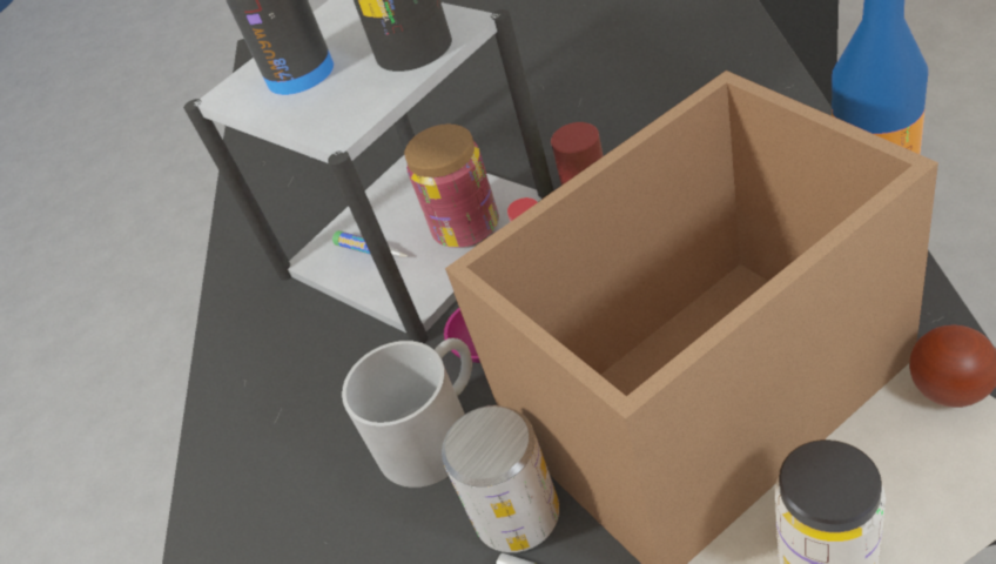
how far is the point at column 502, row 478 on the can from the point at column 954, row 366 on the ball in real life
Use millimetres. Roughly 363 mm
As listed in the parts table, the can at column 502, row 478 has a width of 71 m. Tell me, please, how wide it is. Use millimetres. About 71 mm, going by the photo. Is 71 m a typo?
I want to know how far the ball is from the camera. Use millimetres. Roughly 737 mm
